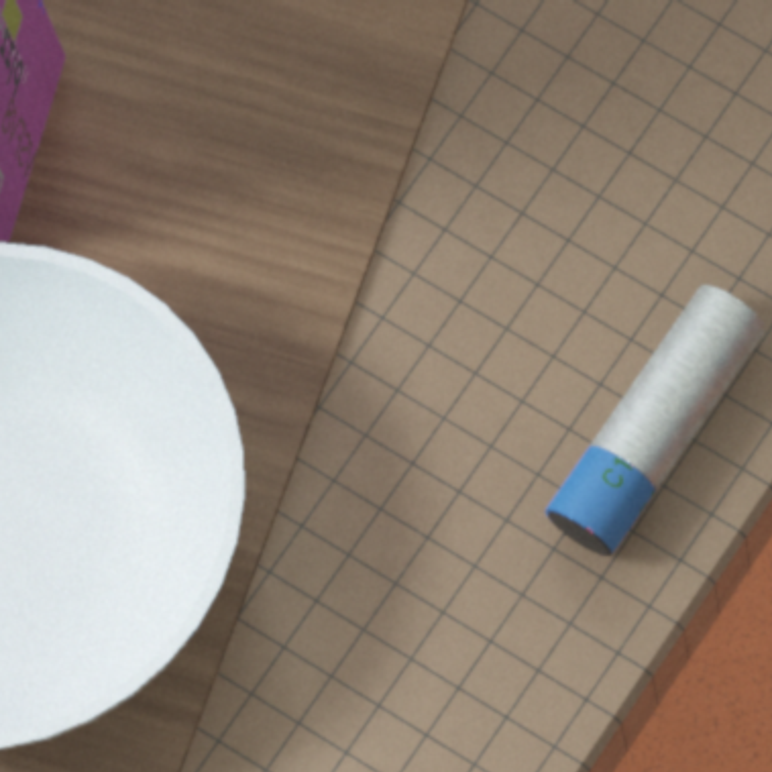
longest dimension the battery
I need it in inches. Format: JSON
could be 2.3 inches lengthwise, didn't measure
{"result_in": 2.6}
